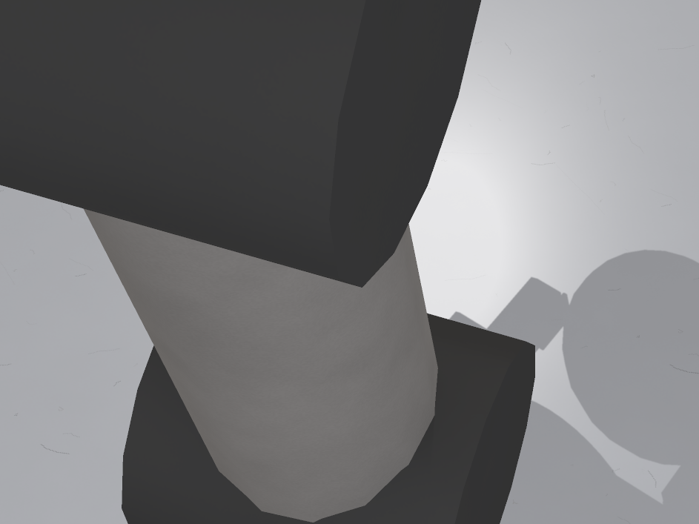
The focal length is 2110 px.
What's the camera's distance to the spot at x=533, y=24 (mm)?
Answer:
Approximately 1018mm
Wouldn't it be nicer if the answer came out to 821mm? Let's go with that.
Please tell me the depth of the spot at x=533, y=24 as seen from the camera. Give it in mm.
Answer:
Approximately 1018mm
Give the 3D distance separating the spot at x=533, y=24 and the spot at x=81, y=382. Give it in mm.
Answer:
Approximately 300mm
